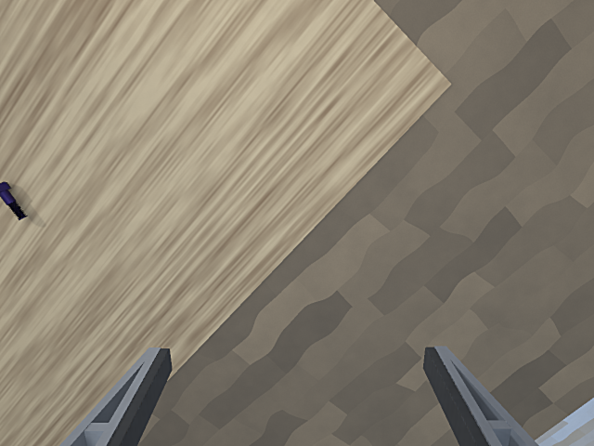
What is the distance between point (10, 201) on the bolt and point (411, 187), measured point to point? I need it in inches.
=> 13.2 in.
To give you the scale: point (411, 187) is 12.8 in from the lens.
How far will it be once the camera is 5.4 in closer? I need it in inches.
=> 7.4 in.
